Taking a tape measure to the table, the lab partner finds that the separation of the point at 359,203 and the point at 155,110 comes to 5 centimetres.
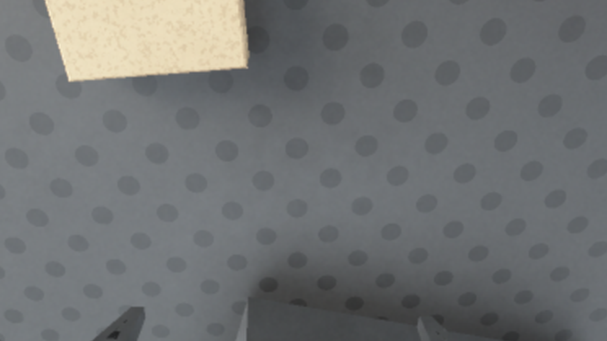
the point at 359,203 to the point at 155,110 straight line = 5 centimetres.
